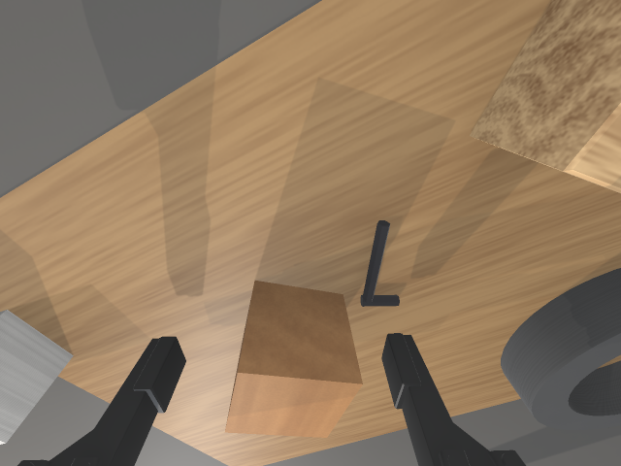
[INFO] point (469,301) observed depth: 126 millimetres.
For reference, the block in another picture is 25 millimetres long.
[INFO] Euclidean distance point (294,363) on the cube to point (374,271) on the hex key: 47 millimetres.
